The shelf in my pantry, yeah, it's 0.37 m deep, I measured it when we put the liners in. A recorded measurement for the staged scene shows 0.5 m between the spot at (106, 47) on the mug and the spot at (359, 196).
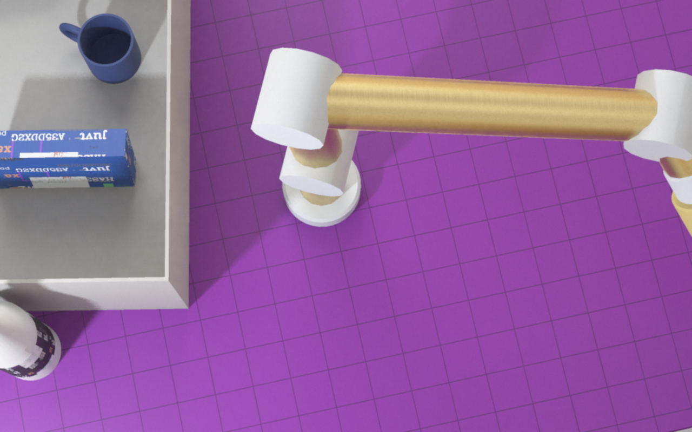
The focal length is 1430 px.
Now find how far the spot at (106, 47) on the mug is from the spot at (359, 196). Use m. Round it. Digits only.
0.5
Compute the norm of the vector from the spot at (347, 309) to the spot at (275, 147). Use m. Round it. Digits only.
0.3
